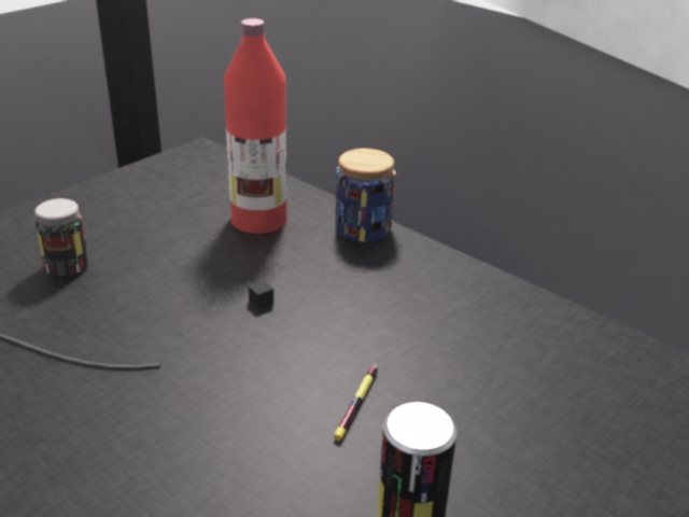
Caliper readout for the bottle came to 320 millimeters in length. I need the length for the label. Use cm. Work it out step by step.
True size = 32.0 cm, as given
There's nothing to calculate: the length is 32.0 cm.
